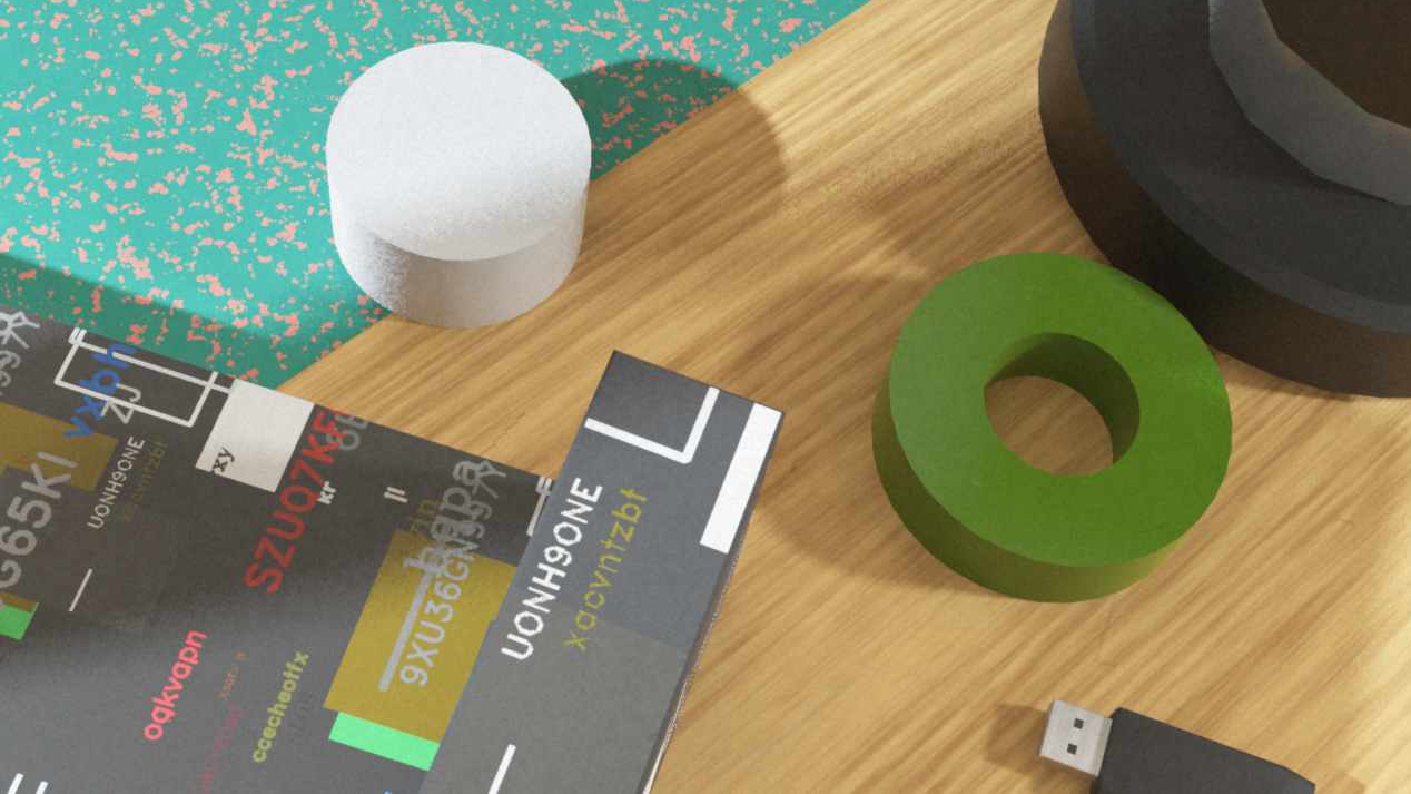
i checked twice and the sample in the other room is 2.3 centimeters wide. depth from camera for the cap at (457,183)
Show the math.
Real size ≈ 5.0 cm
Opposite edges: (329, 185), (588, 185)
Size in the image = 588 - 329 = 259 px
Focal length ≈ 2020 px
Depth = focal length × real size / size in the image = 2020 × 5.0 / 259 = 39.0 cm
